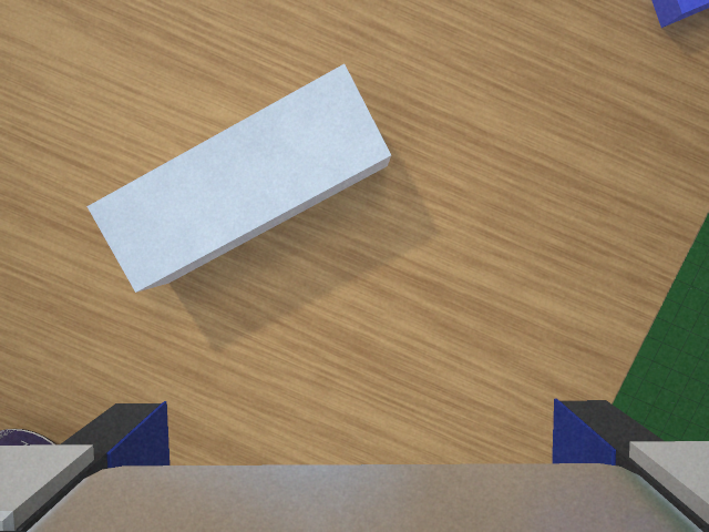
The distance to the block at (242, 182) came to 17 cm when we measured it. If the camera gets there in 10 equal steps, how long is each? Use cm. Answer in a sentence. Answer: That comes to 1.7 cm.
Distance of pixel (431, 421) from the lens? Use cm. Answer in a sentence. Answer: That's 20.7 cm.
